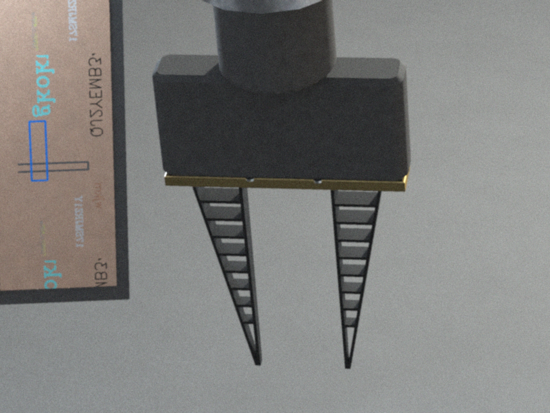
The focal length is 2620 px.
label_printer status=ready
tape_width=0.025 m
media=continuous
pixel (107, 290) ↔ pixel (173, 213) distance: 0.44 m
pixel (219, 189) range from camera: 1.32 m
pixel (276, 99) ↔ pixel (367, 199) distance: 0.08 m
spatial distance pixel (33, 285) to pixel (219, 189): 0.54 m
